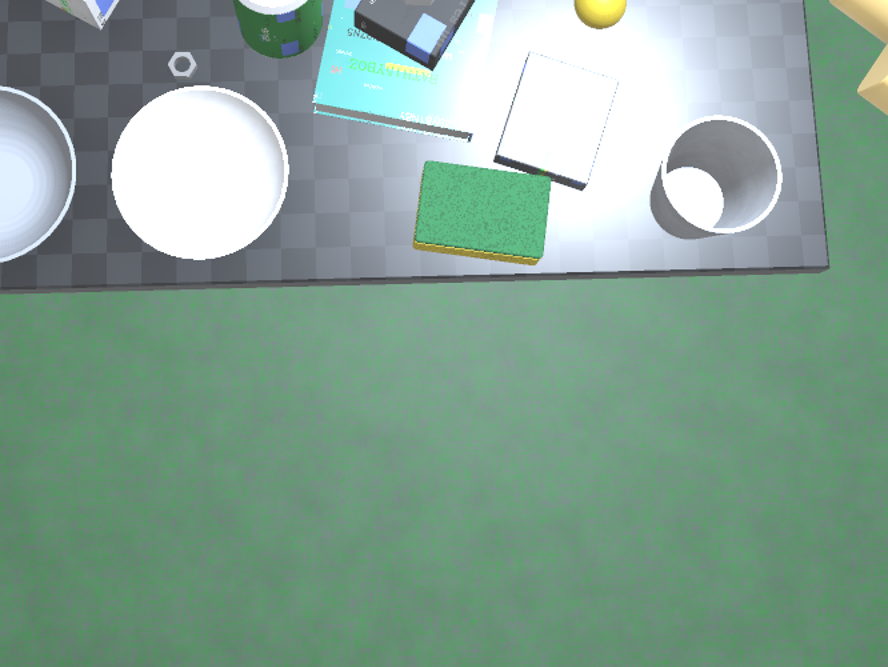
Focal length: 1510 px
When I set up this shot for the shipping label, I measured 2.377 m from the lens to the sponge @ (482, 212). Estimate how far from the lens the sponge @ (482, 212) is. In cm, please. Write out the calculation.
Distance = 237.7 cm, as given
So the depth is 237.7 cm.
